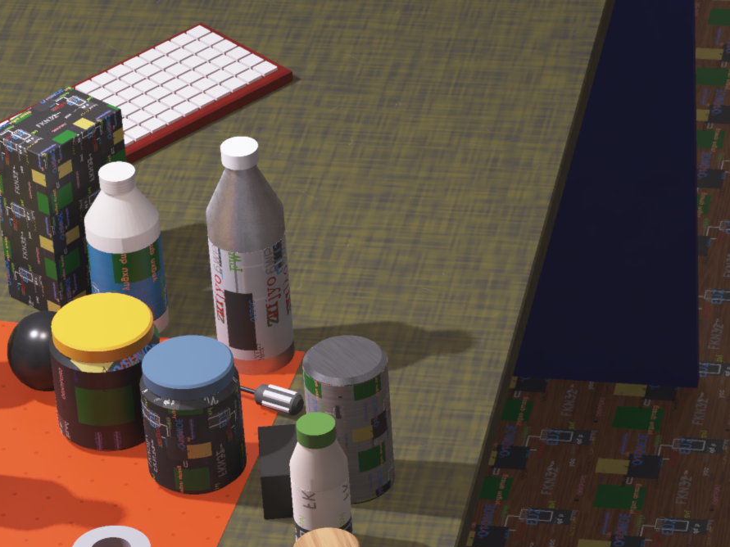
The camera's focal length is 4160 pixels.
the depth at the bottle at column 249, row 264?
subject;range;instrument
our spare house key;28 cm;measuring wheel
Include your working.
Actual span ≈ 6.3 cm
Endpoints: (209, 259), (286, 252)
Span in pixels = √((286 - 209)² + (259 - 252)²) = 77 px
Distance from the camera = focal length · actual span / span in pixels = 4160 · 6.3 / 77 = 340.4 cm
